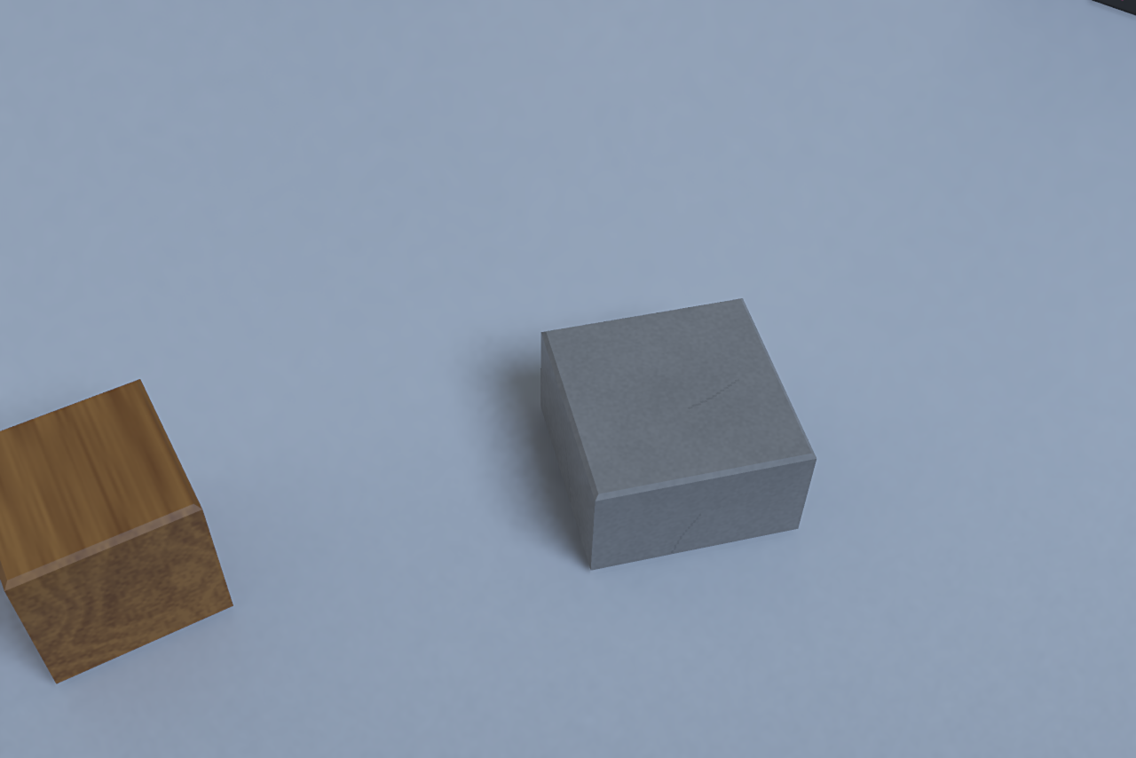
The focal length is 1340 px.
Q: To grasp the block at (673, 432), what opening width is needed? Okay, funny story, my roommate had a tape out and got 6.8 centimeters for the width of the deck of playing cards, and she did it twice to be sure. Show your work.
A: Distance from the camera: about 20.6 cm
Edge pixels: (555, 453), (791, 405)
Size in the image = sqrt((791 - 555)^2 + (453 - 405)^2) = 241 px
Real size = distance from the camera * size in the image / focal length = 20.6 * 241 / 1340 = 3.7 cm
